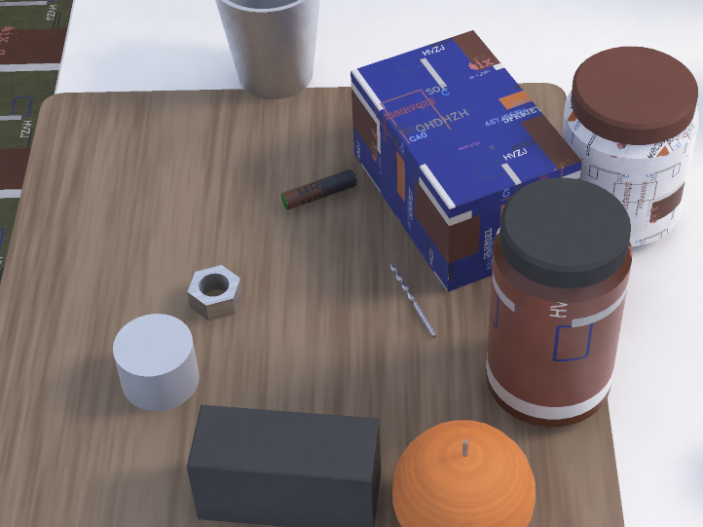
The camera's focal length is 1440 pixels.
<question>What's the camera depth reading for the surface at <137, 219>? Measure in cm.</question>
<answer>83.3 centimetres</answer>
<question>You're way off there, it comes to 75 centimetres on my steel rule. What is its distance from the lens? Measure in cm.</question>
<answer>75 centimetres</answer>
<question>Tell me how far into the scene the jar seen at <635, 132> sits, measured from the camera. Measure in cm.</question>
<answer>66.4 centimetres</answer>
